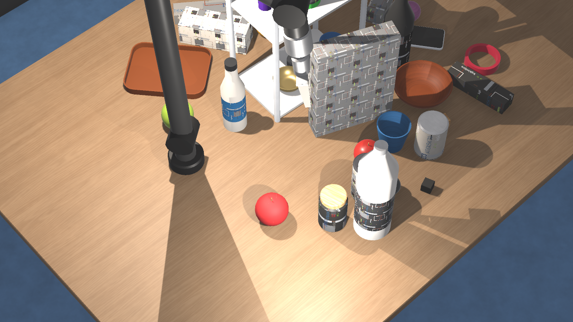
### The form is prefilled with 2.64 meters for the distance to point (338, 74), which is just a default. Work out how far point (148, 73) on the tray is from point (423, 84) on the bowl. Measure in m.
0.72 meters

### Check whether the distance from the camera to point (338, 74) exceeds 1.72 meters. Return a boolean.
true

